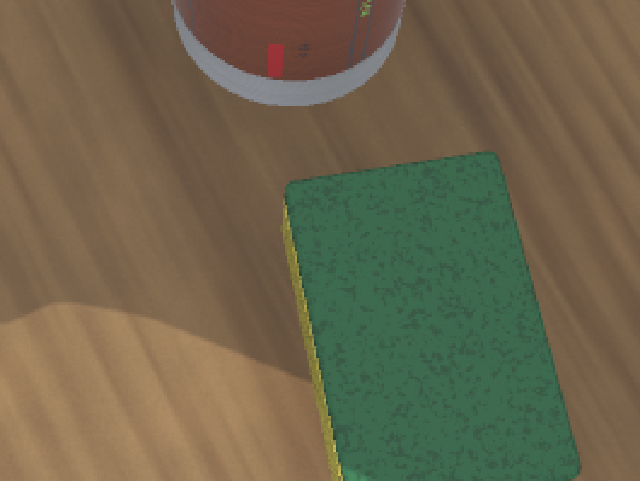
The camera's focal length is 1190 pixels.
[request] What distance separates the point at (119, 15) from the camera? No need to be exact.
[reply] 14 in.
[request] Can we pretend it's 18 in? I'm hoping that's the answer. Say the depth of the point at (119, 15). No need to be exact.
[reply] 14 in.
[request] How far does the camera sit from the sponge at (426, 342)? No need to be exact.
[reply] 11 in.
